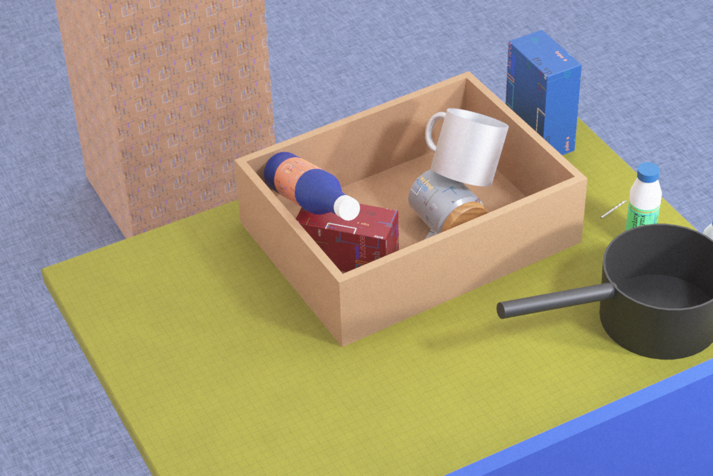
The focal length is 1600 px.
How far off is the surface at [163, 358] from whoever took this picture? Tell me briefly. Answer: Its depth is about 2.17 m.
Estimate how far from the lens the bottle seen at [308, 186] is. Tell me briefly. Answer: 2.18 m from the camera.
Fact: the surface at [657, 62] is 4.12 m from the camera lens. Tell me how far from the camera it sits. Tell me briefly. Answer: I'll go with the given 4.12 m.
